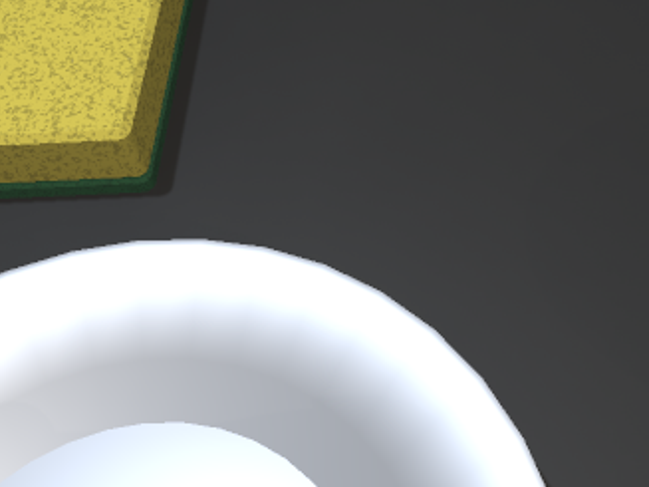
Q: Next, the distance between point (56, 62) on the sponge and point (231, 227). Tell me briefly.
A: roughly 0.071 meters
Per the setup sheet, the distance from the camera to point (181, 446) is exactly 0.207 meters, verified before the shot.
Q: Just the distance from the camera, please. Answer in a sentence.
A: The depth is 0.207 meters.
